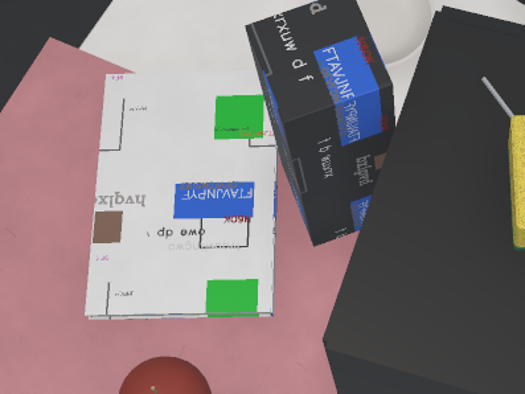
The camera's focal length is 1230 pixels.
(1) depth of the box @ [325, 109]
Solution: Approx. 29 inches.
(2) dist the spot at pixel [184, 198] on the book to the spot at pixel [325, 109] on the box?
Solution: Approx. 8.9 inches.
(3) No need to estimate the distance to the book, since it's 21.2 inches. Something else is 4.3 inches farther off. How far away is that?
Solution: 25.5 inches.
